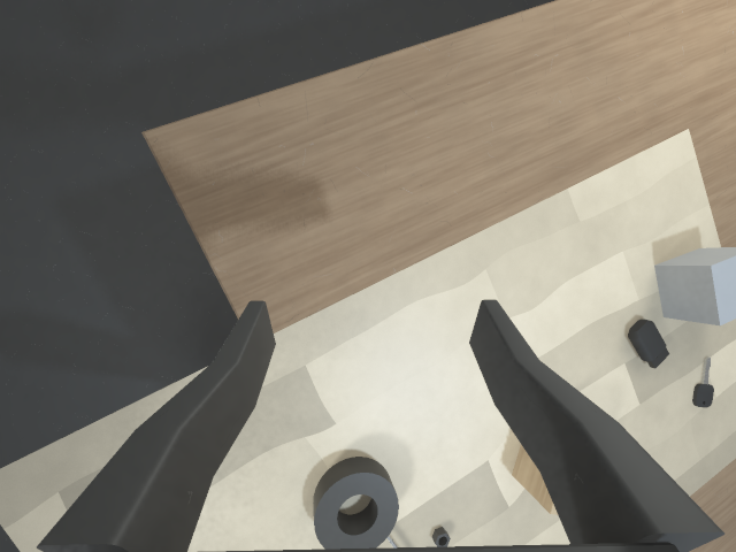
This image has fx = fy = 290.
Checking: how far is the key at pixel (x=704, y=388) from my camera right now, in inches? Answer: around 12.7 inches
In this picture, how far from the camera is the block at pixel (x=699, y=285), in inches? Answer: around 10.8 inches
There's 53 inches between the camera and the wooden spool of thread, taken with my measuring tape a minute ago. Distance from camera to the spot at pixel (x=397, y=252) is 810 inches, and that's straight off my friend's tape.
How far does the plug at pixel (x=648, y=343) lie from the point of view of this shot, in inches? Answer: around 11.4 inches
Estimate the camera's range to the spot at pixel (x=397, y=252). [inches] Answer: 810 inches can't be right. It looks like about 9.5 inches.
